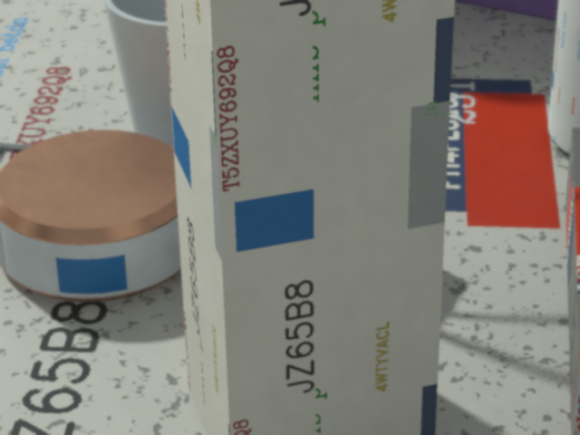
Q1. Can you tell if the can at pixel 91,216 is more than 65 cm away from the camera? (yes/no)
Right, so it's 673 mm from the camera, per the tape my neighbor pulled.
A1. yes

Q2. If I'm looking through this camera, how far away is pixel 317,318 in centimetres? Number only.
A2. 54.7

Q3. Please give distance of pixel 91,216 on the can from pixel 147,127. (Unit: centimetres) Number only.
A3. 10.1

